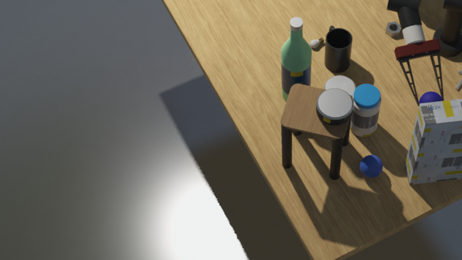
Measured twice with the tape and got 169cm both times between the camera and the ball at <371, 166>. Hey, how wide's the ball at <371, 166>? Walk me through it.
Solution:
Depth = 169.0 cm (as stated)
Edges: (363, 158), (379, 174)
Apparent span = sqrt((379 - 363)^2 + (174 - 158)^2) = 23 px
Focal length: about 800 px
Real span = depth * apparent span / focal length = 169.0 * 23 / 800 = 4.9 cm
